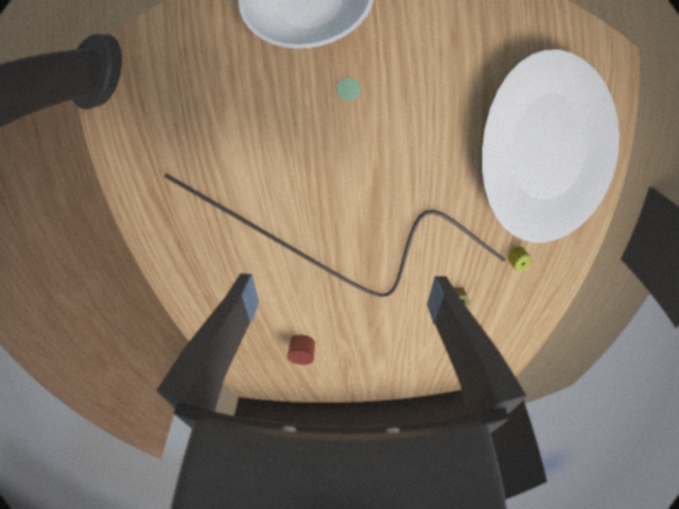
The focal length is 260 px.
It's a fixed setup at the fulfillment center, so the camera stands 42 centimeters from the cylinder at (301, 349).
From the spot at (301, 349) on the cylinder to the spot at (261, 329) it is 8.4 centimeters.
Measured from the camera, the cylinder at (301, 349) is 42 centimeters away.
